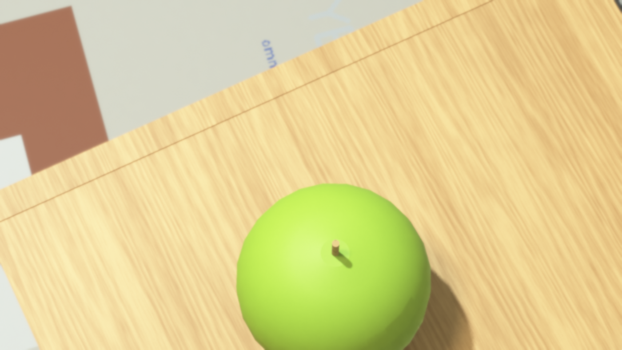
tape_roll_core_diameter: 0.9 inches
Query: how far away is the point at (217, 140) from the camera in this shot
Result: 27.7 inches.
